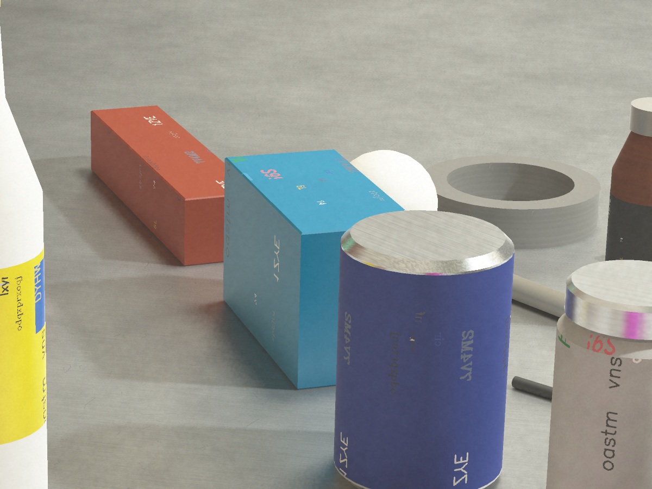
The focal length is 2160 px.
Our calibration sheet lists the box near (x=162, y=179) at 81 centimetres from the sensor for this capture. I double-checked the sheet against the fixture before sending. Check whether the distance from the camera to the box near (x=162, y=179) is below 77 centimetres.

No

